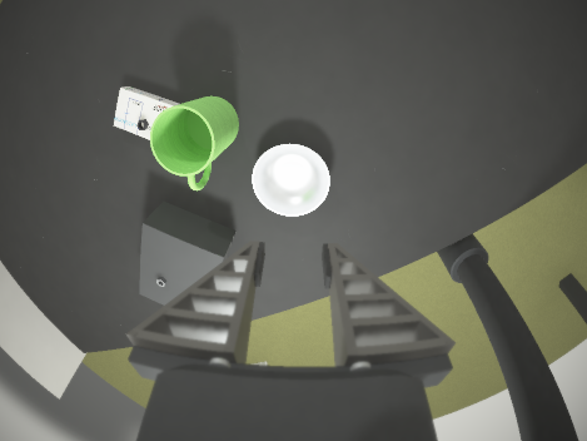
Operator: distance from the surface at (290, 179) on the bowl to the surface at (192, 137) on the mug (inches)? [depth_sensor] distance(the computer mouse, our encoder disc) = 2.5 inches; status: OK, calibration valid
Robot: 6.6
